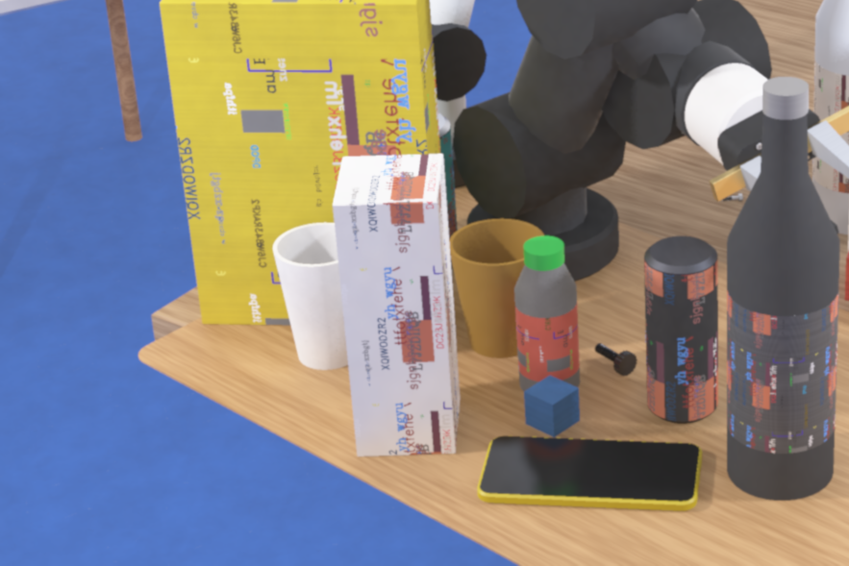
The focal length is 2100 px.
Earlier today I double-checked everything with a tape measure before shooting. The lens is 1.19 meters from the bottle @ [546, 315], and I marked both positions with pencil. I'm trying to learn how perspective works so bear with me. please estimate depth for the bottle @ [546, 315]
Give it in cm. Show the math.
Distance from the camera ≈ 119.0 cm (your figure)
So the depth is 119.0 cm.
